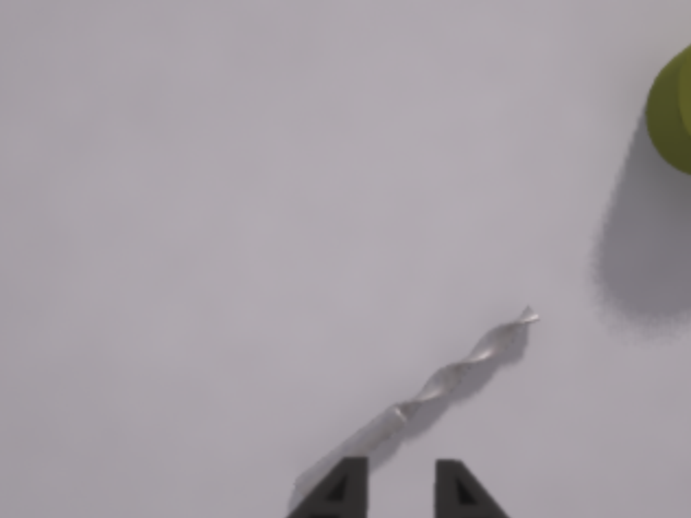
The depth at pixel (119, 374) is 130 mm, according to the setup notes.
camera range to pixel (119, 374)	130 mm
